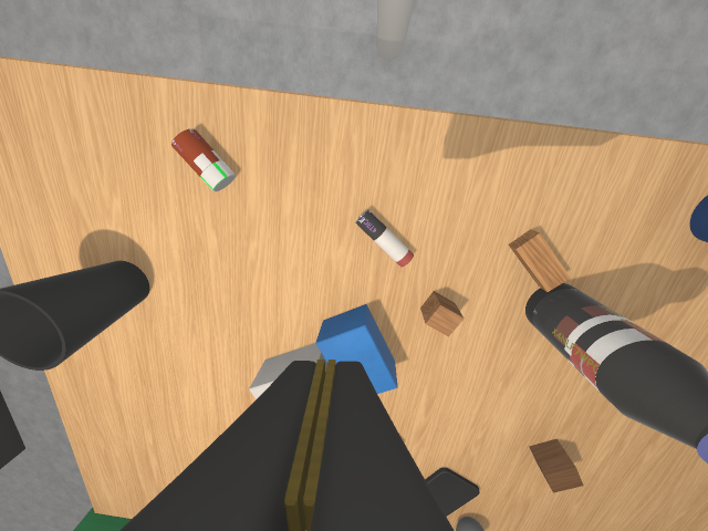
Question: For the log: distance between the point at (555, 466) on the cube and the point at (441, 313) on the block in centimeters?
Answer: Approx. 26.3 cm.

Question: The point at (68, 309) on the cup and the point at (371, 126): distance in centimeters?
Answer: Approx. 30.2 cm.

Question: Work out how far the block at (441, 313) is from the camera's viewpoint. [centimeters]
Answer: Approx. 26.6 cm.

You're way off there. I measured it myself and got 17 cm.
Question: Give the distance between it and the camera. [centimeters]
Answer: 17 cm.

